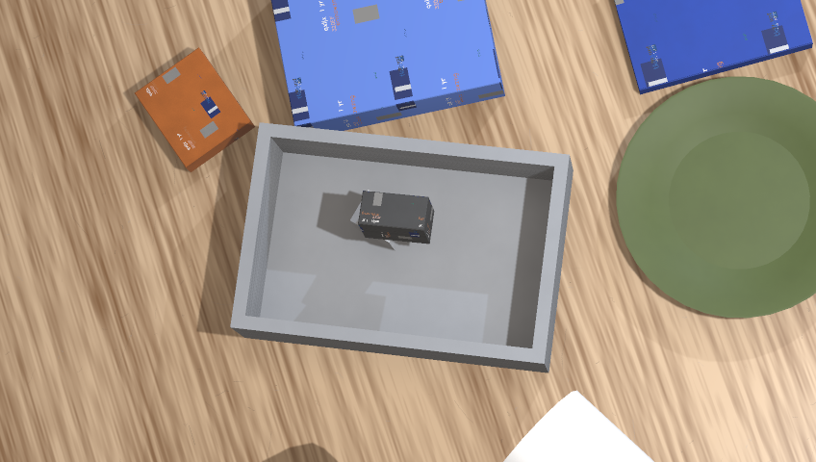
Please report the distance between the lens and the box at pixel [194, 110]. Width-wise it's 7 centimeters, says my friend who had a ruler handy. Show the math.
True size ≈ 7.0 cm (as stated)
Endpoints: (161, 133), (227, 87)
Size in pixels = √((227 - 161)² + (133 - 87)²) = 80 px
Focal length ≈ 2380 px
Distance from the camera = focal length · true size / size in pixels = 2380 · 7.0 / 80 = 208.2 cm
